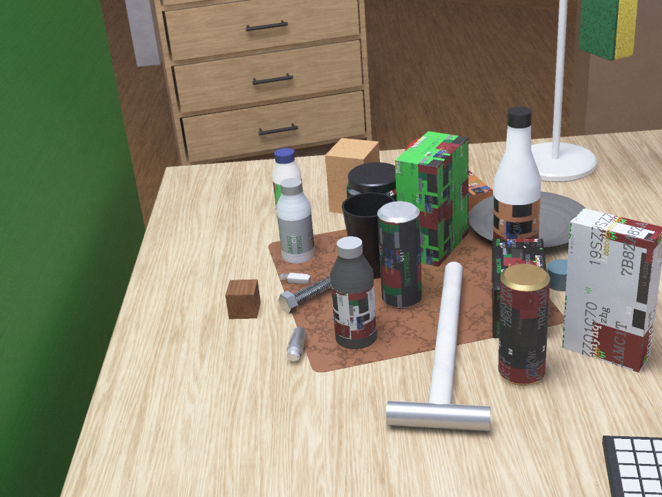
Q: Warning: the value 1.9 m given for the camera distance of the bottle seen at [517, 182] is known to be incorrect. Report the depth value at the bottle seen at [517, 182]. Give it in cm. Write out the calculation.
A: Actual size ≈ 5.3 cm
Edge pixels: (497, 172), (539, 173)
Apparent size = √((539 − 497)² + (173 − 172)²) = 42 px
Focal length ≈ 920 px
Depth = focal length × actual size / apparent size = 920 × 5.3 / 42 = 116.1 cm
